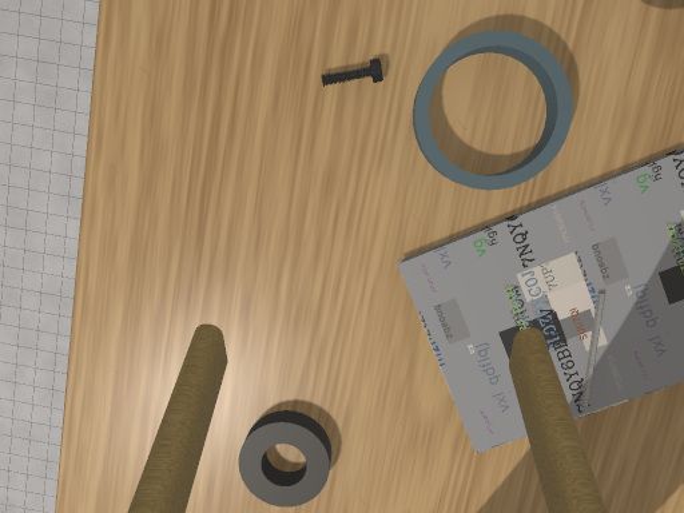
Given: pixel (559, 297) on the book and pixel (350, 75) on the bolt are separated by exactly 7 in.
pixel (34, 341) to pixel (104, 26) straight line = 33 in
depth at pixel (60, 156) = 38 in
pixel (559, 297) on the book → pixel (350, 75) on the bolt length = 7 in
